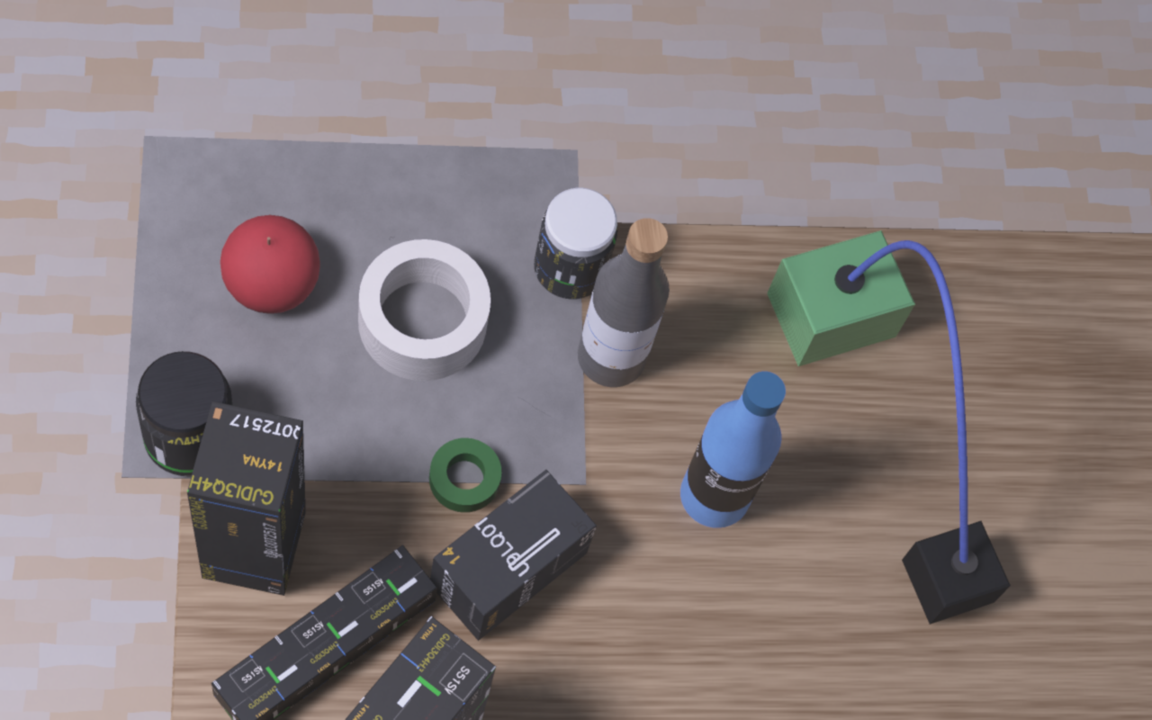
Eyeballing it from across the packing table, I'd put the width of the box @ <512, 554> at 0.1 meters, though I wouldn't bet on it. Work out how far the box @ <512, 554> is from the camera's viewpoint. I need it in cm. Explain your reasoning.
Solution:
Real span ≈ 7.7 cm
Endpoints: (484, 518), (541, 589)
Span in pixels = √((541 − 484)² + (589 − 518)²) = 91 px
Focal length ≈ 2160 px
Depth = focal length × real span / span in pixels = 2160 × 7.7 / 91 = 182.8 cm
